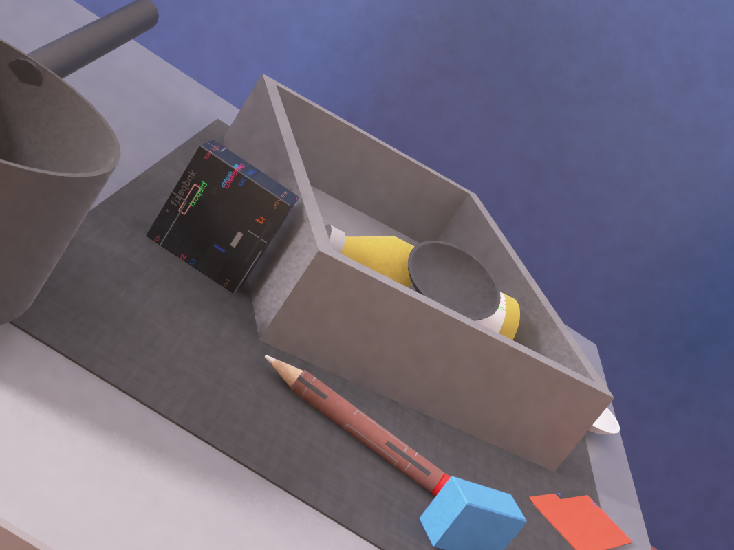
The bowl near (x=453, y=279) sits 33.1 inches from the camera.
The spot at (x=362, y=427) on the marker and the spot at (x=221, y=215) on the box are 7.1 inches apart.
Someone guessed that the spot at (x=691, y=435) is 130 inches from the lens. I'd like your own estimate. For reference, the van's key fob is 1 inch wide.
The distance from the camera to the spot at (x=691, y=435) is 128.4 inches.
